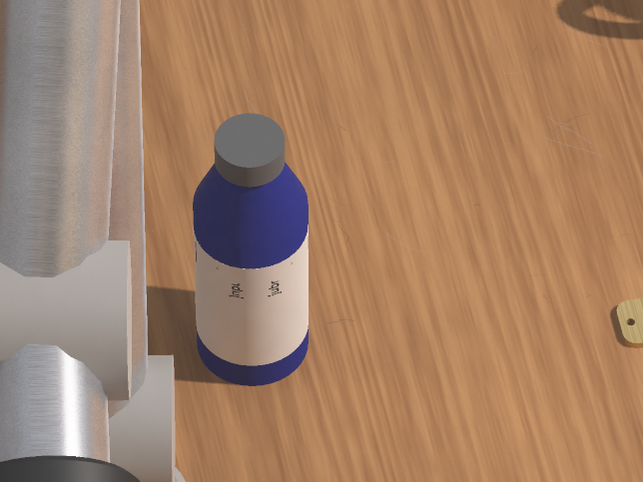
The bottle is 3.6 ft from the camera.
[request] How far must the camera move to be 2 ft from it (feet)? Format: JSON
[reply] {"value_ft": 1.6}
